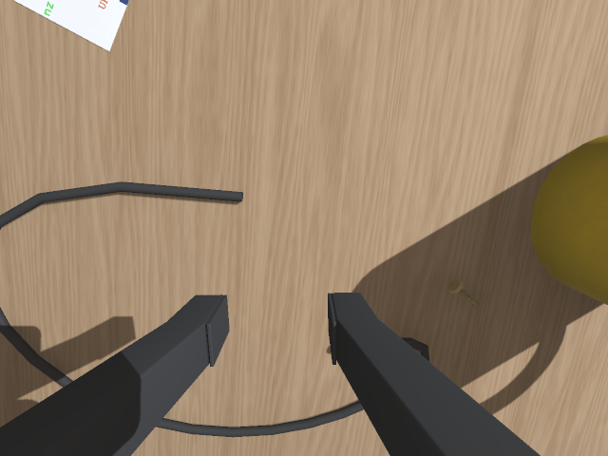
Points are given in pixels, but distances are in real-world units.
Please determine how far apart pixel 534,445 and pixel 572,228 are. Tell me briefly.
Around 13.4 cm, point to point.
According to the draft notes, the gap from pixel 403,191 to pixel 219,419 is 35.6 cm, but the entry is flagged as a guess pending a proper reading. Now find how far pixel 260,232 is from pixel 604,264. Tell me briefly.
roughly 14.1 cm
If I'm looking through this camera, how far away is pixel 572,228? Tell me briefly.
About 14.1 cm from the camera.
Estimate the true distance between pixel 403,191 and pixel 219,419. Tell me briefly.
approx 15.7 cm
